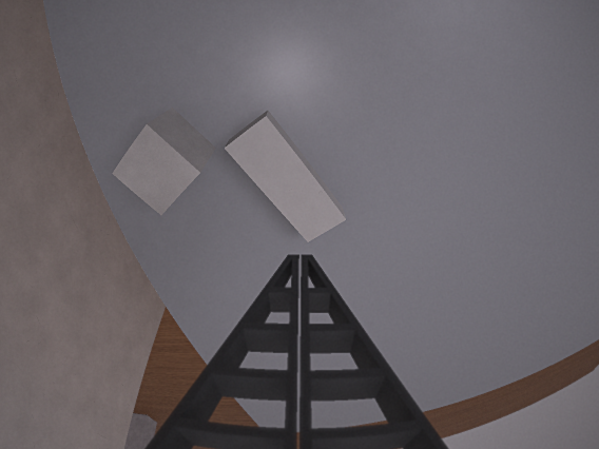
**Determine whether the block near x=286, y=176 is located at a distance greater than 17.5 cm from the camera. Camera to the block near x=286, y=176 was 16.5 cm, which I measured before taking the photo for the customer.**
no

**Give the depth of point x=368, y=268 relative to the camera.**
22.6 cm

